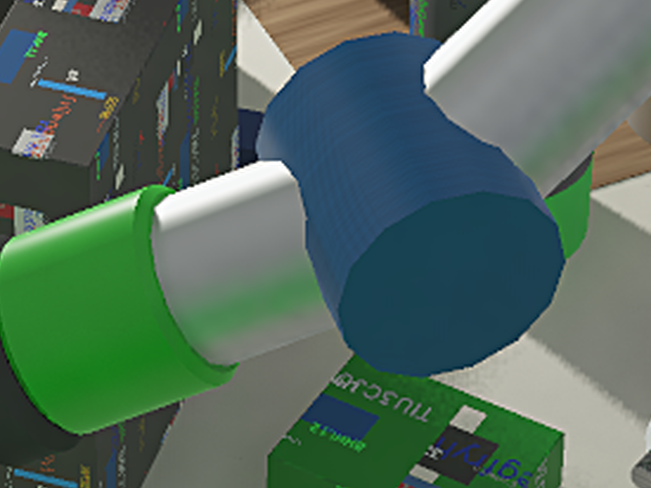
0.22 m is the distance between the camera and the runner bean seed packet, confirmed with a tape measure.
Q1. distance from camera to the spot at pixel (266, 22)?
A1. Around 1.859 m

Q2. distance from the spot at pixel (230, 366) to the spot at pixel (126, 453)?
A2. Around 0.362 m

